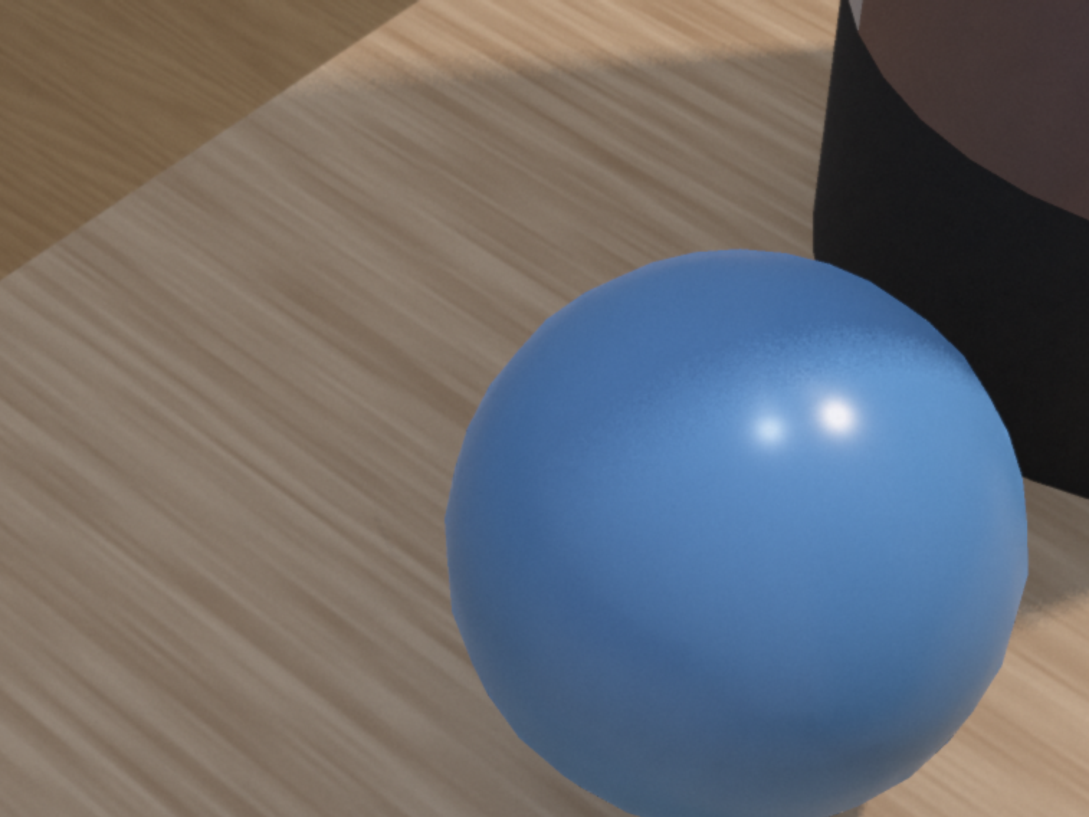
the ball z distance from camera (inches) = 7.1
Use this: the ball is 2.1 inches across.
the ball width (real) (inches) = 2.1
